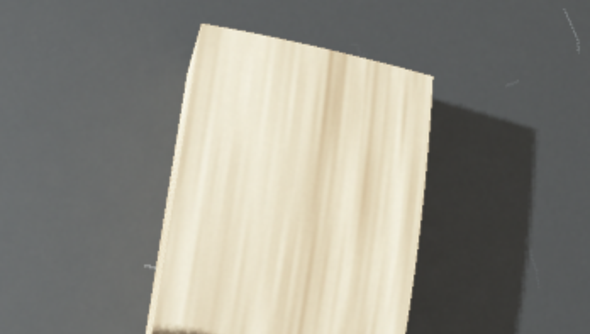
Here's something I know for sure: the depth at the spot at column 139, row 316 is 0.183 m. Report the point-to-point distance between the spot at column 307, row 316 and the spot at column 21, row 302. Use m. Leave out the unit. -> 0.09
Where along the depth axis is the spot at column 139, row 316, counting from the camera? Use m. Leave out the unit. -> 0.183
